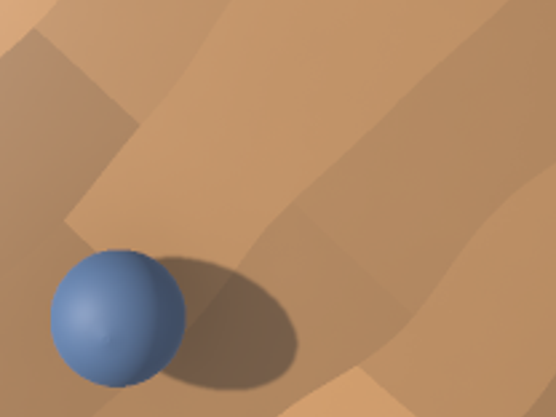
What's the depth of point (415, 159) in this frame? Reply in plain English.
Point (415, 159) sits about 10.6 inches away.
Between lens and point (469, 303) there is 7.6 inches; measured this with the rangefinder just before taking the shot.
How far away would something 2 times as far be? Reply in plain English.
Going by the figure you gave, it's 15.2 inches.
